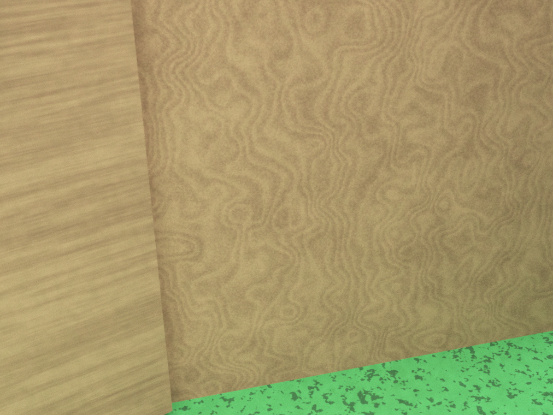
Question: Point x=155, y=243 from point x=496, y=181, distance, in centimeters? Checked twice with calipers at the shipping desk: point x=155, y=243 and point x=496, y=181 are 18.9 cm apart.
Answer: 18.9 cm

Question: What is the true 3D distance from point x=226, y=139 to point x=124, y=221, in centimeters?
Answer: roughly 6.2 cm

